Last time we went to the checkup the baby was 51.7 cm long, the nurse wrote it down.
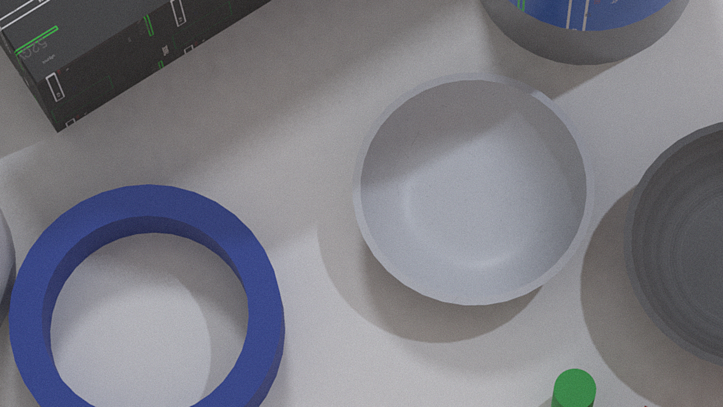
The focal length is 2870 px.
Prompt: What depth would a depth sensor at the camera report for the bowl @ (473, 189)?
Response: 107.9 cm

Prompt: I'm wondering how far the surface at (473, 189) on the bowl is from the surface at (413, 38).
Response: 6.6 cm

